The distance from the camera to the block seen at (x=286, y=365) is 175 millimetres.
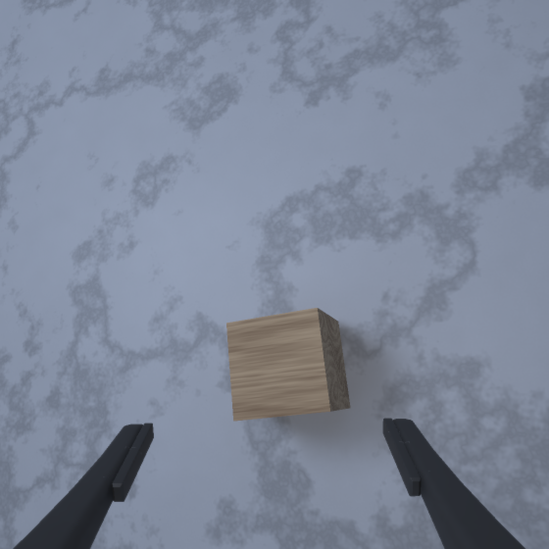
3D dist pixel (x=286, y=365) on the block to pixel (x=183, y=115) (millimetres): 164
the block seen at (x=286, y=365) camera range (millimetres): 175
